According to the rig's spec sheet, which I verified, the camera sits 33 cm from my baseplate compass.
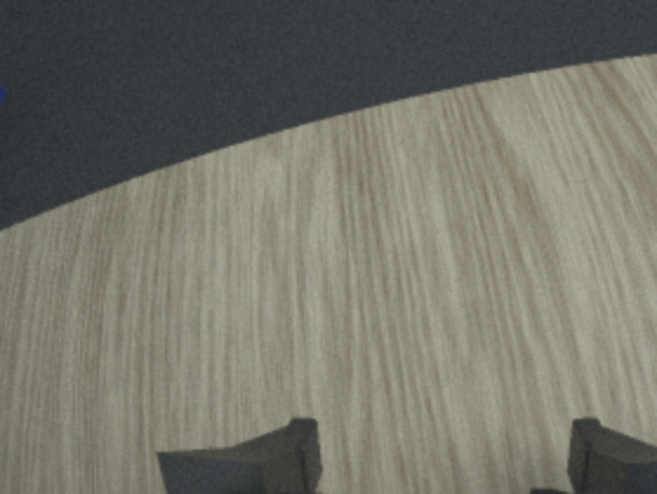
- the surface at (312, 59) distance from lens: 127.9 cm
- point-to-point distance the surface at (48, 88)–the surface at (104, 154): 58.4 cm
